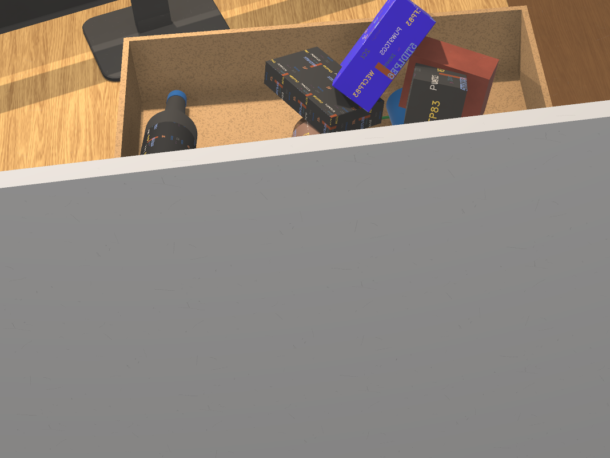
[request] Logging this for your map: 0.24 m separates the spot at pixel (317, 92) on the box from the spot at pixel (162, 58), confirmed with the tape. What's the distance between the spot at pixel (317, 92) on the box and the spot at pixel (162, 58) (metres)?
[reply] 0.24 m
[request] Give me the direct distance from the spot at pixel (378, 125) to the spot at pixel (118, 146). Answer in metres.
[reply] Around 0.33 m
